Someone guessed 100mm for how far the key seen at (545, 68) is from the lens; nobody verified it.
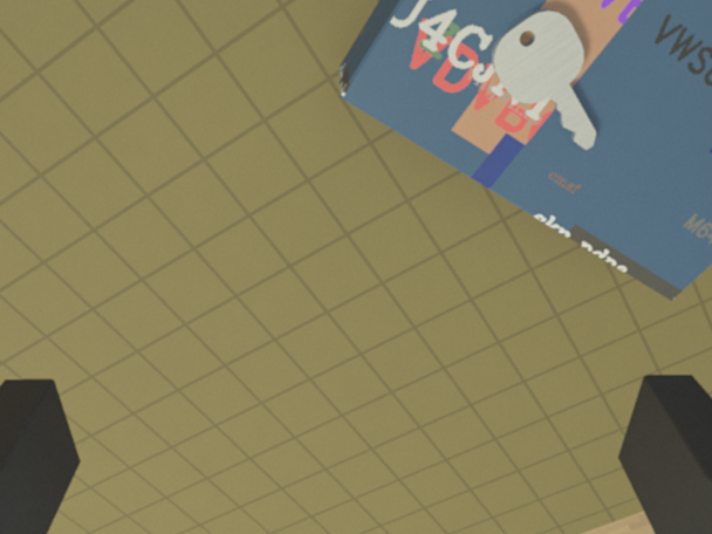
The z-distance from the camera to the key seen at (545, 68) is 165mm.
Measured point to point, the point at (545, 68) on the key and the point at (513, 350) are 135mm apart.
